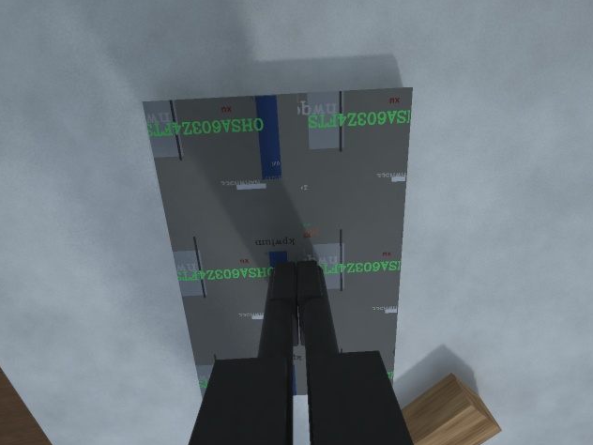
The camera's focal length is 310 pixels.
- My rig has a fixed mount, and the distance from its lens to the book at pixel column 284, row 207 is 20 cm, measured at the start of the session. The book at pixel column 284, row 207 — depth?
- 20 cm
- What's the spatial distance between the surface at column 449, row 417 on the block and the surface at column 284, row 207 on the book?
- 21.5 cm
